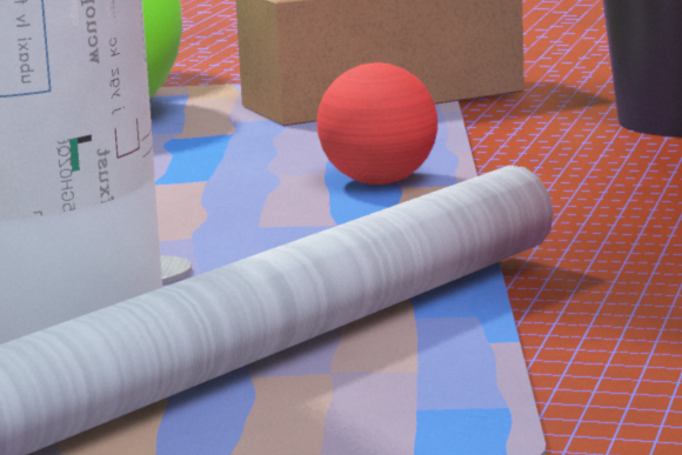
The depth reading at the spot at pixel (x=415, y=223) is 0.519 m.
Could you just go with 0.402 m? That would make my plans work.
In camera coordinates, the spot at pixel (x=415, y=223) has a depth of 0.519 m.
